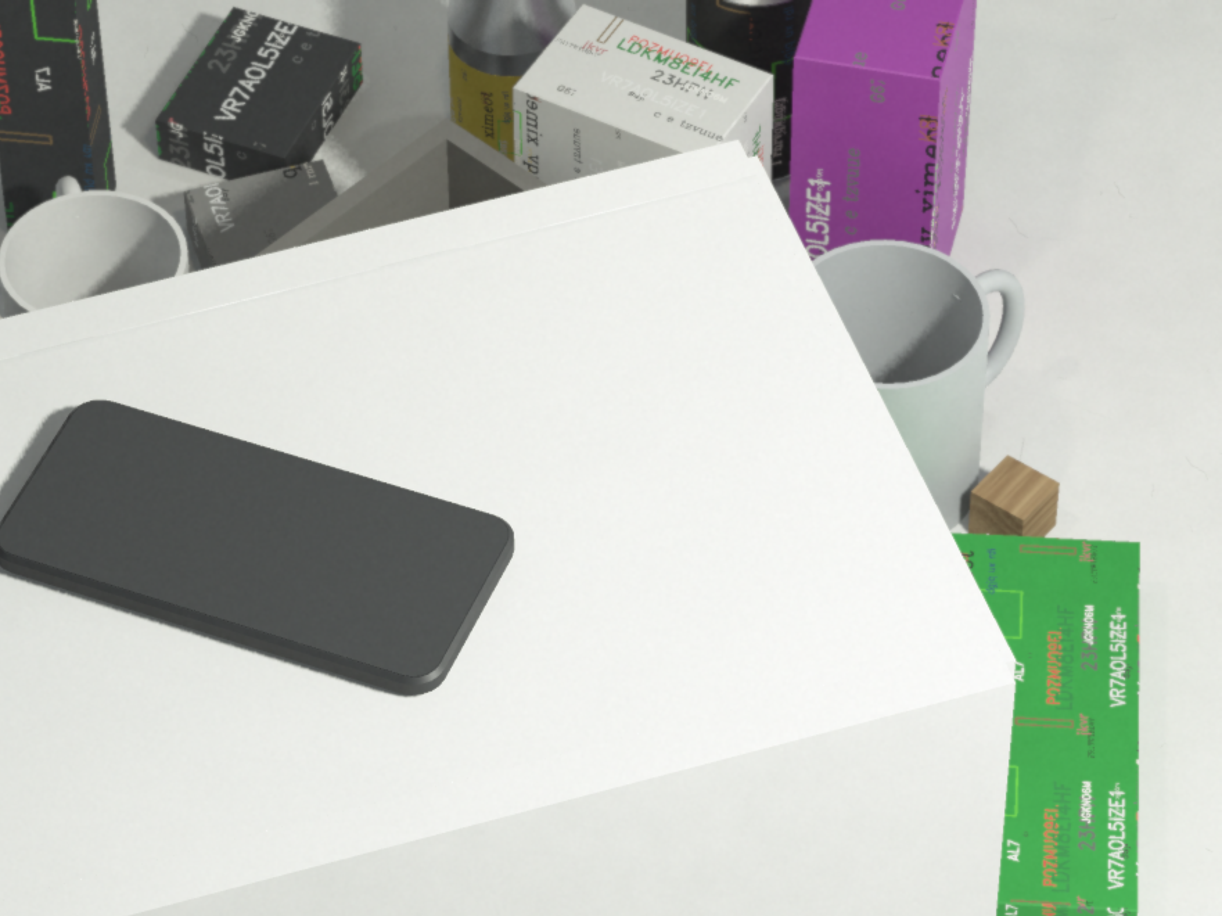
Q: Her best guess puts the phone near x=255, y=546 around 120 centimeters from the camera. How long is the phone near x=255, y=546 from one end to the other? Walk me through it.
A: Distance from the camera ≈ 163.0 cm
Endpoints: (30, 475), (480, 614)
Apparent size = √((480 - 30)² + (614 - 475)²) = 471 px
Focal length ≈ 5210 px
True size = distance from the camera × apparent size / focal length = 163.0 × 471 / 5210 = 14.7 cm
